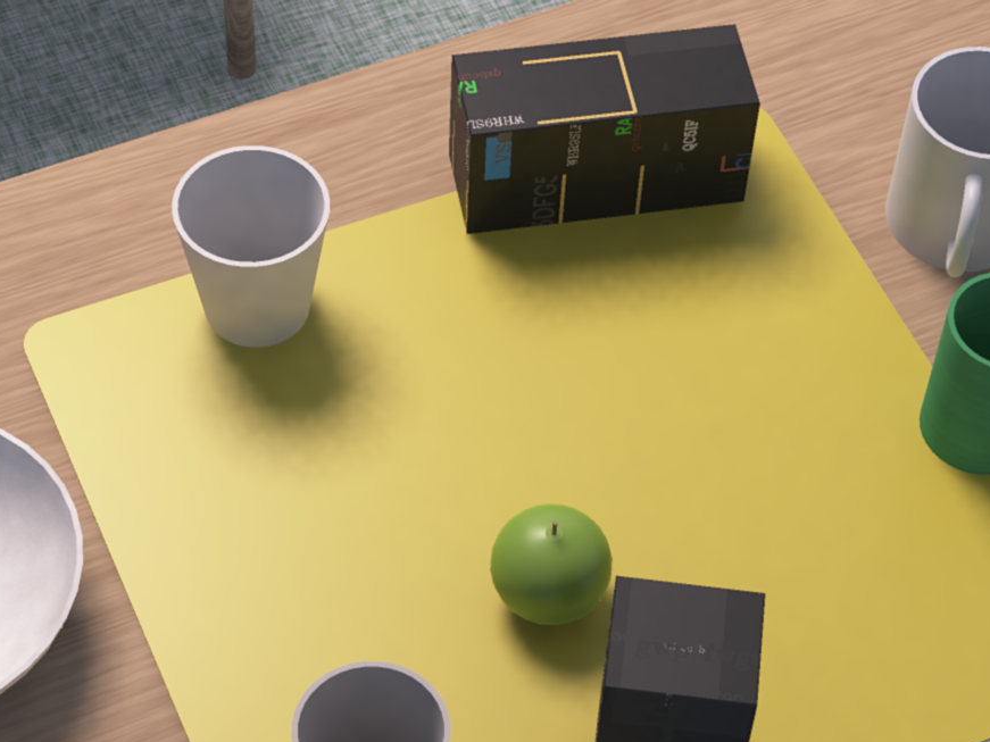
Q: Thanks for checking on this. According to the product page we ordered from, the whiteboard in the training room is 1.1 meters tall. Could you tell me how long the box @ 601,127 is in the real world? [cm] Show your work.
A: Depth: about 159.3 cm
Opposite edges: (449, 145), (758, 111)
Apparent span = sqrt((758 - 449)^2 + (145 - 111)^2) = 311 px
Focal length: about 2760 px
Real span = depth * apparent span / focal length = 159.3 * 311 / 2760 = 18.0 cm
